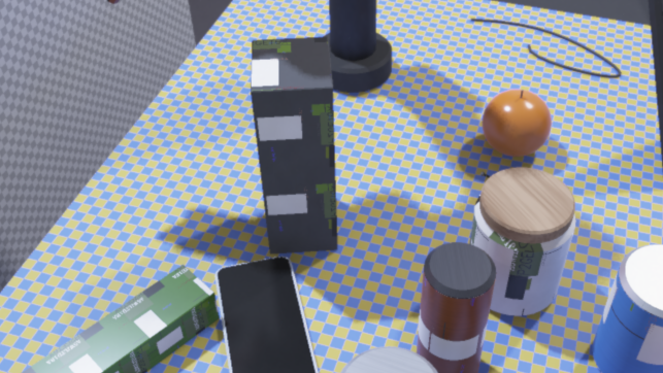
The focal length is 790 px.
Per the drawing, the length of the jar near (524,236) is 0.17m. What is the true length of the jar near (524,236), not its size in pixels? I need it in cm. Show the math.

Real size ≈ 17.0 cm, as given
No estimate is needed, so the answer is 17.0 cm.
